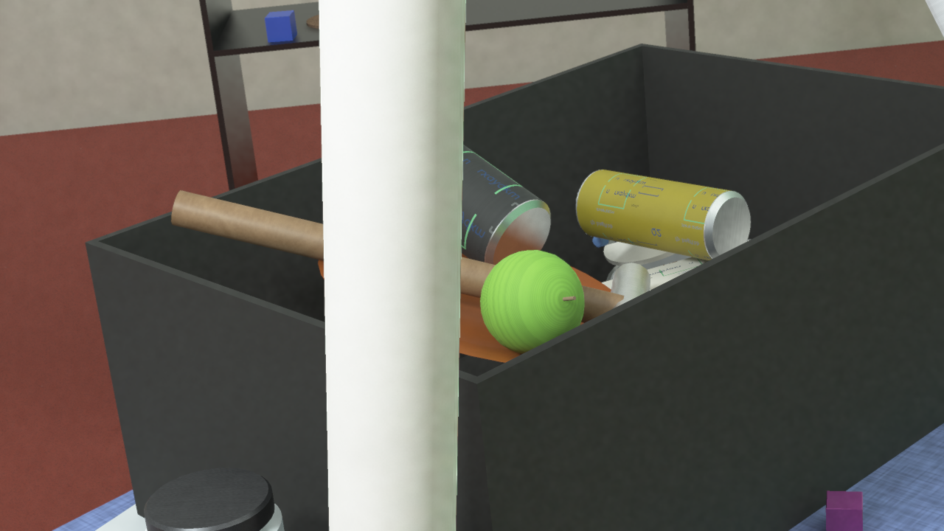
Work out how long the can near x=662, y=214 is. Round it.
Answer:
Around 14 cm
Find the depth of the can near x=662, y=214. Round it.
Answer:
Around 123 cm
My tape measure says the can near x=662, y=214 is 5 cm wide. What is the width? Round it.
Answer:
5 cm
